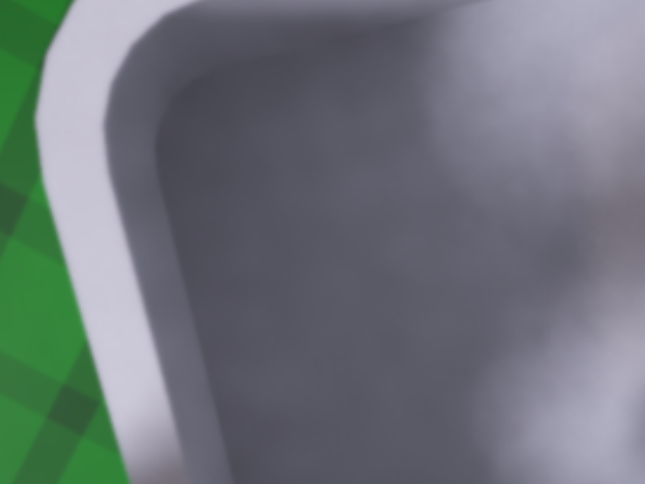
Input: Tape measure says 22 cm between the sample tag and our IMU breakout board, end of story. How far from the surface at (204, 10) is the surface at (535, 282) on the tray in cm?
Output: Around 7.3 centimetres, point to point.
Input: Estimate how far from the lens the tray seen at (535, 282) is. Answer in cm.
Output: It's 11.5 centimetres away.
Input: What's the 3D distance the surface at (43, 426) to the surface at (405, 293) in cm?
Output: About 6.9 centimetres apart.
